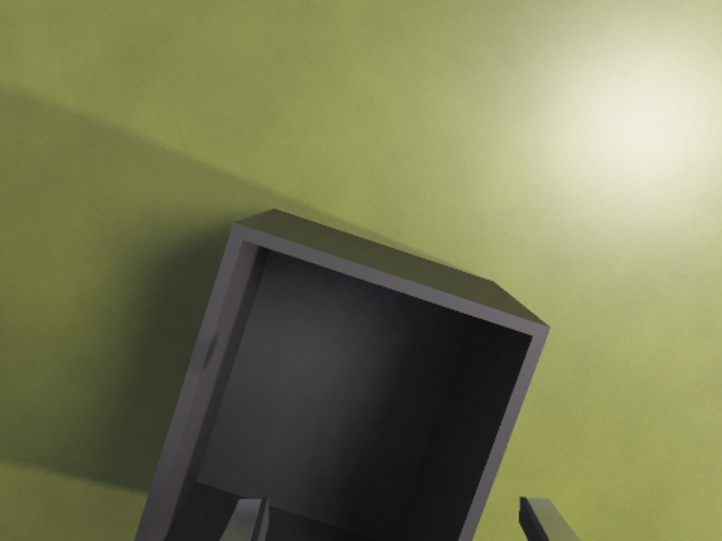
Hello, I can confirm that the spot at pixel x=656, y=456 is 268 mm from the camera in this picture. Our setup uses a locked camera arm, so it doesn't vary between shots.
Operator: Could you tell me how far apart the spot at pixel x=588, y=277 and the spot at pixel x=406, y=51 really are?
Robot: ~95 mm
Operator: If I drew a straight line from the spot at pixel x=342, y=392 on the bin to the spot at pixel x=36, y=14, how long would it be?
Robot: ~158 mm
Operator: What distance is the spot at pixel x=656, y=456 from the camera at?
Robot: 268 mm
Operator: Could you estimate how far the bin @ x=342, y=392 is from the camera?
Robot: ~263 mm
